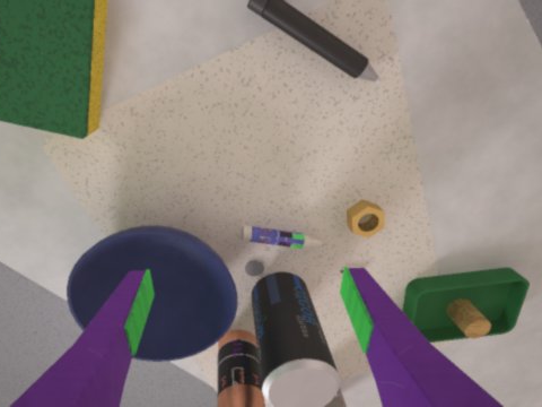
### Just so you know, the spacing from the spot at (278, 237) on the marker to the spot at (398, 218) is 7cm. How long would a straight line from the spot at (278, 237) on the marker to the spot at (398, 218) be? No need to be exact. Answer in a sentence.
The vector from the spot at (278, 237) on the marker to the spot at (398, 218) has a length of 7cm.

